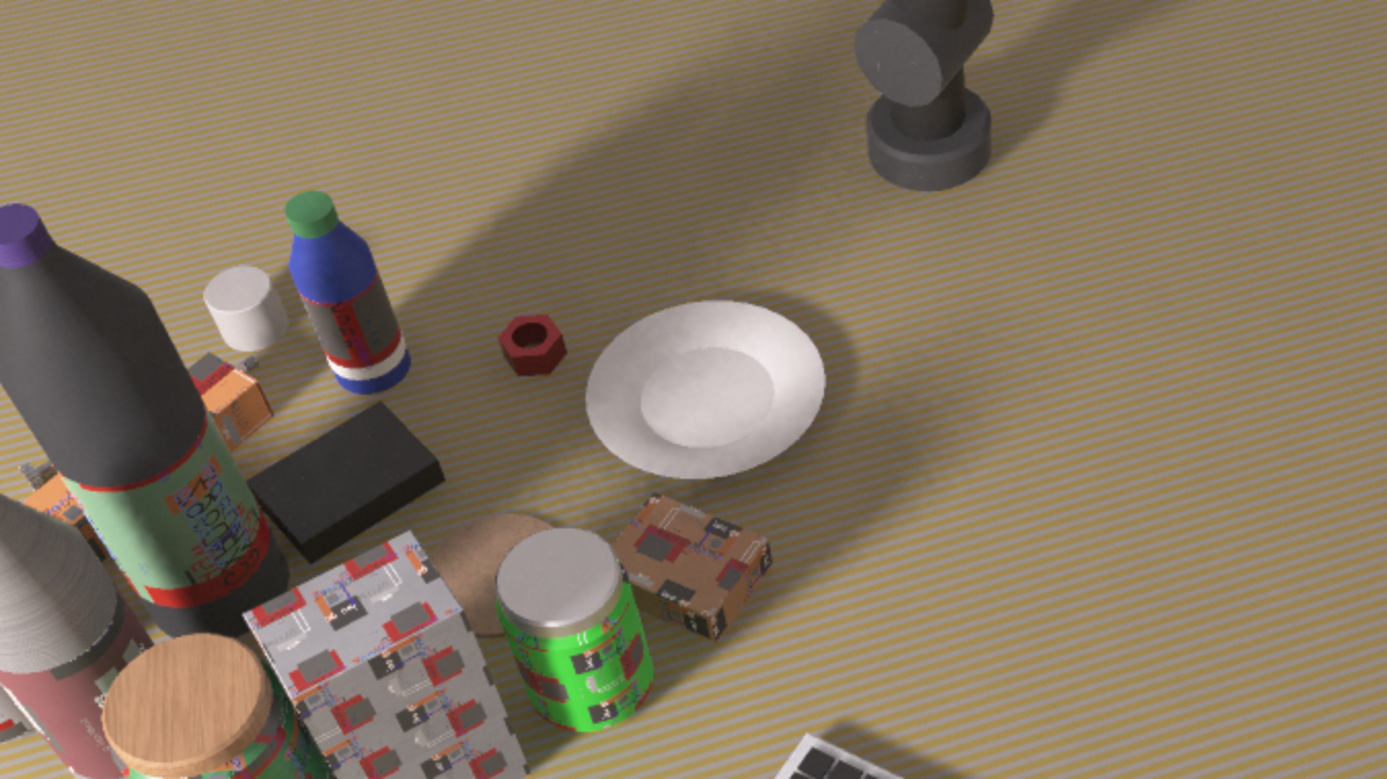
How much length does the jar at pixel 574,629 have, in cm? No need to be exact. approximately 12 centimetres
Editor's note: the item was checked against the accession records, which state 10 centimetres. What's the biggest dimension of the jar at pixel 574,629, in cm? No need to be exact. 10 centimetres
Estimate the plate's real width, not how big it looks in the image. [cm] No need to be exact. approximately 13 centimetres
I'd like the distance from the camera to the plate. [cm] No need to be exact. approximately 103 centimetres
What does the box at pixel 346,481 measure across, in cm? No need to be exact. approximately 8 centimetres
